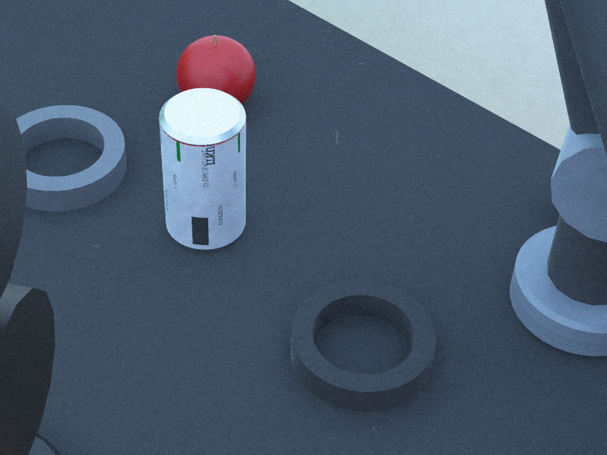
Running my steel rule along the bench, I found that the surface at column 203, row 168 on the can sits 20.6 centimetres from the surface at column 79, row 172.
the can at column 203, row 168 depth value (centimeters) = 106.4
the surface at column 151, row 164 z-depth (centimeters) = 122.8
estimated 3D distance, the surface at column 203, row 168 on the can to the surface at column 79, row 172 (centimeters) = 20.6
